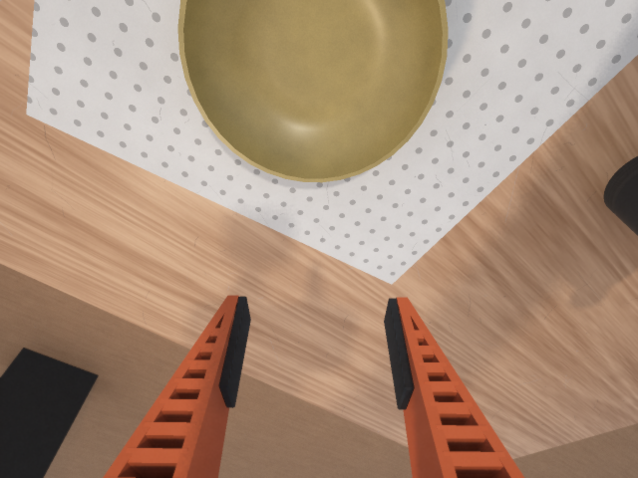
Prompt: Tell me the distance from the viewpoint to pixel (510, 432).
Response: It's roughly 58 cm from the lens.

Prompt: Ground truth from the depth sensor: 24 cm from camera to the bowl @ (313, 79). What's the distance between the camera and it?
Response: The camera is 24 cm from the bowl @ (313, 79).

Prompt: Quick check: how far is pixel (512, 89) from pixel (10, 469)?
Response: Straight line: 215 cm.

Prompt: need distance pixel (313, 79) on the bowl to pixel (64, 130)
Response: It comes to 19 cm.

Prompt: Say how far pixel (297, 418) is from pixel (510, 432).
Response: 183 cm

